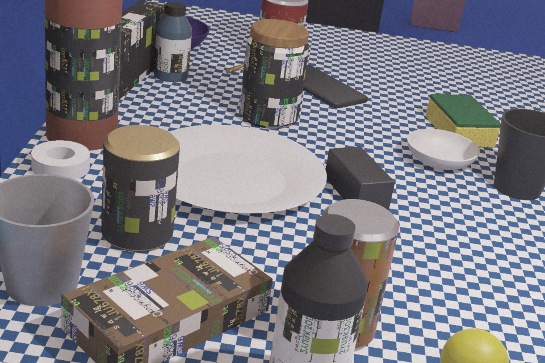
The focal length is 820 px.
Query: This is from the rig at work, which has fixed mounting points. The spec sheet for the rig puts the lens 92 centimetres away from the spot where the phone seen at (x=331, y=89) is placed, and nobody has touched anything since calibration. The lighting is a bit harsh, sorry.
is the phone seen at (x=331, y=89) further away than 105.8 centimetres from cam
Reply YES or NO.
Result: NO
